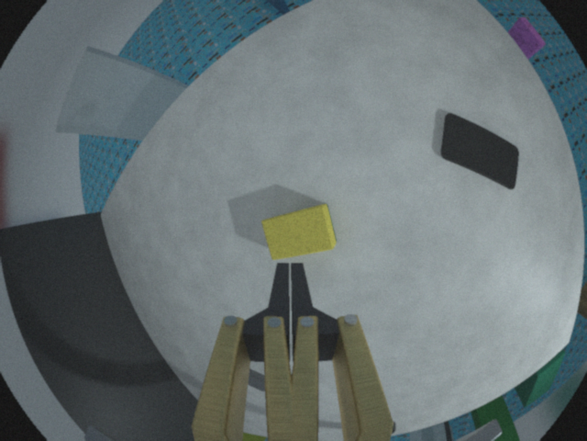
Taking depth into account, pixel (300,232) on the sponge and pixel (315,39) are 0.307m apart.
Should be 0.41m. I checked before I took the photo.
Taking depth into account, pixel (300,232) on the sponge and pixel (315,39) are 0.41m apart.
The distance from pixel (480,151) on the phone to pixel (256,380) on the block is 0.762m.
